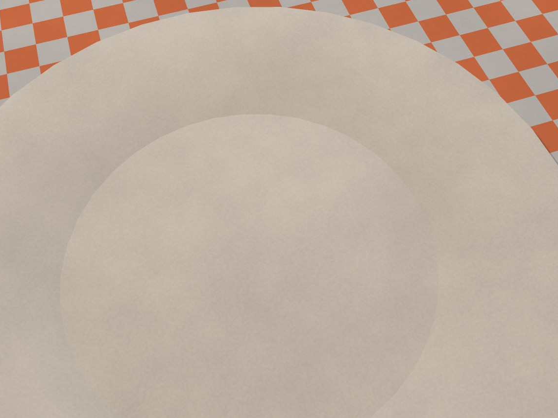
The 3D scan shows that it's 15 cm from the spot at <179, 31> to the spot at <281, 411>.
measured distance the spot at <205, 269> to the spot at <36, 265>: 5 cm
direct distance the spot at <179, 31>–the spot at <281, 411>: 15 cm
